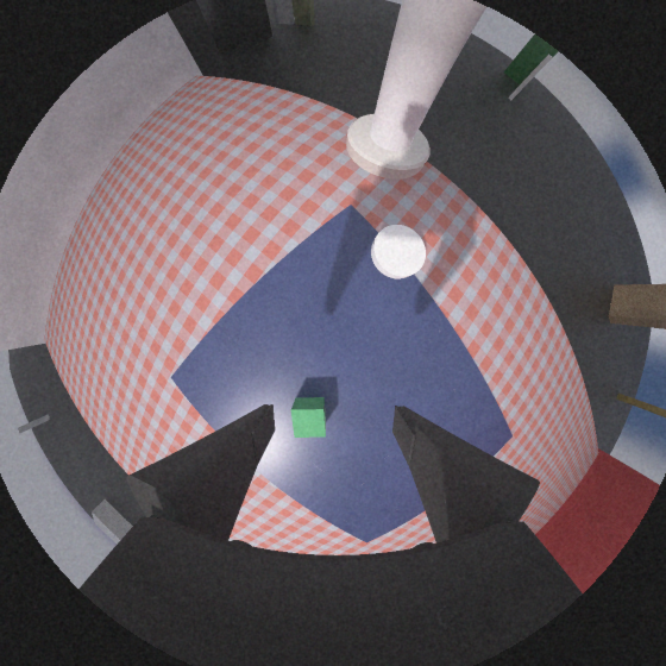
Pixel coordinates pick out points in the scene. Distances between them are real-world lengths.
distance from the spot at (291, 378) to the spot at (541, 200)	1.66 m
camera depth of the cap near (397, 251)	0.18 m
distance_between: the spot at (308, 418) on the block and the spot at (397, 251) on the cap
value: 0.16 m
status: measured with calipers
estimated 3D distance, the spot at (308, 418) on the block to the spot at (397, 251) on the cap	0.16 m
